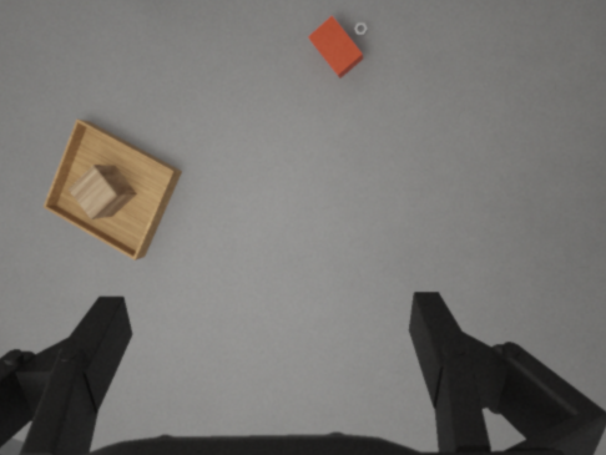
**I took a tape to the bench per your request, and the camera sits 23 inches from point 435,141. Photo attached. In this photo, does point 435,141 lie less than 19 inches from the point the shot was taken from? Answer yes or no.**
No.

